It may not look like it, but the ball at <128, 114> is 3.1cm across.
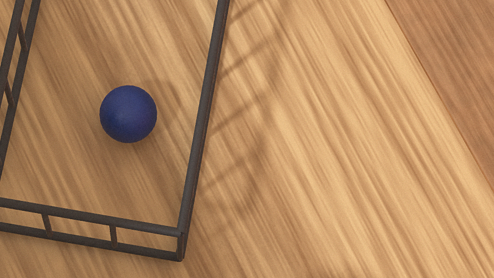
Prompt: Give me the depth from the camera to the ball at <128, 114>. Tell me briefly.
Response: 84cm from the camera.

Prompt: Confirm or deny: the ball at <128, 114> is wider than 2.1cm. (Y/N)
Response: Y

